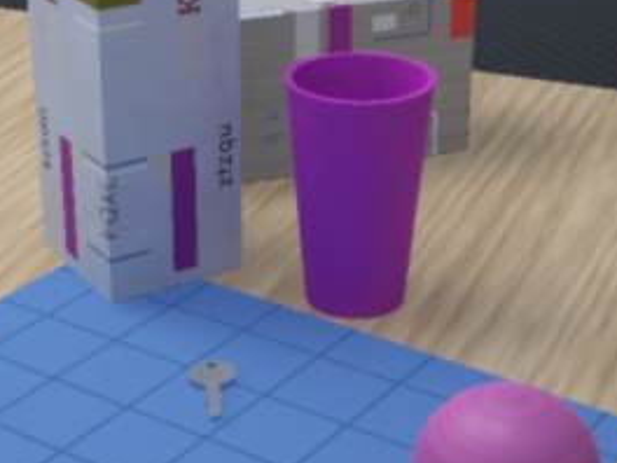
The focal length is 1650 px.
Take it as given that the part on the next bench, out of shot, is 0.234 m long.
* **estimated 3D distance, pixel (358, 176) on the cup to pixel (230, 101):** 0.08 m
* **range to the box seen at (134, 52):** 0.722 m
